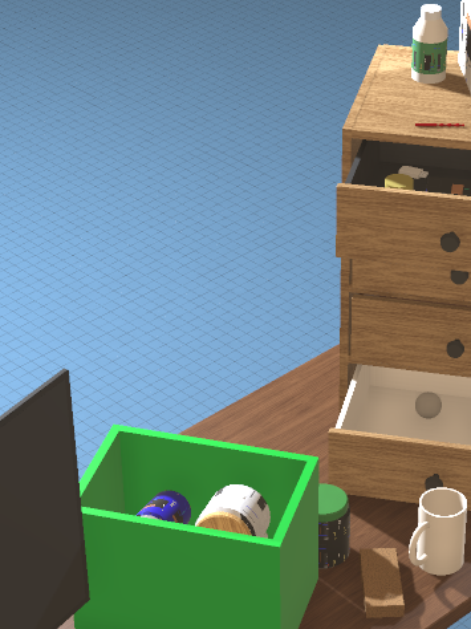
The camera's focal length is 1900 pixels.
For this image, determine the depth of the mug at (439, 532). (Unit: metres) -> 2.69 m.
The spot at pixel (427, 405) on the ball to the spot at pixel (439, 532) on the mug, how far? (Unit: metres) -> 0.35 m.
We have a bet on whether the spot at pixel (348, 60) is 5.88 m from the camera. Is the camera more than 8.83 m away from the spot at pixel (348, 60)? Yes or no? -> No.
